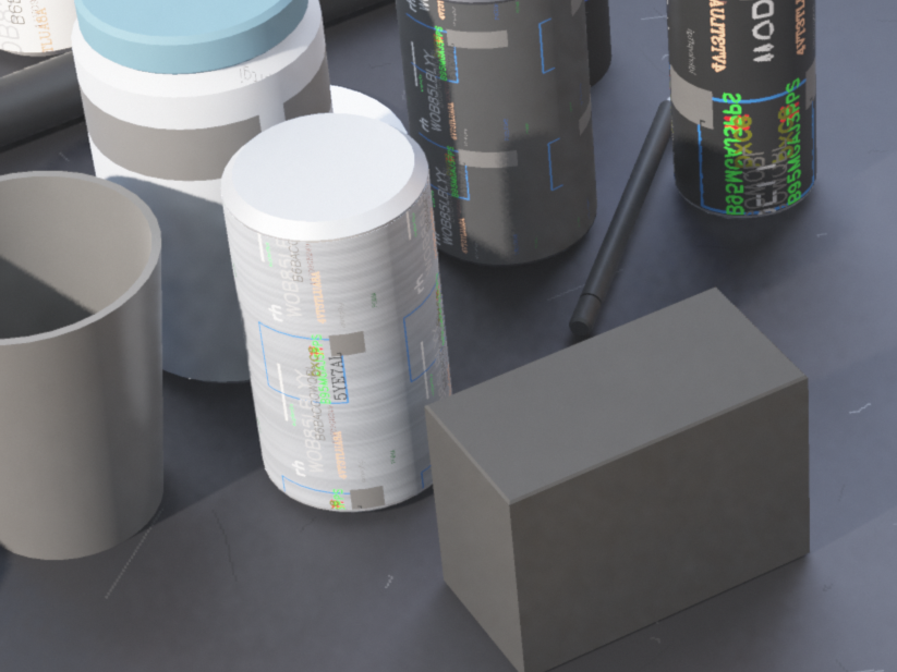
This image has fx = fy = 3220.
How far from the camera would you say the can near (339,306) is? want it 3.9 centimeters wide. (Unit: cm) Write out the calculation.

Real size ≈ 6.5 cm
Edge pixels: (242, 328), (441, 297)
Apparent size = √((441 - 242)² + (328 - 297)²) = 201 px
Depth = focal length × real size / apparent size = 3220 × 6.5 / 201 = 104.1 cm
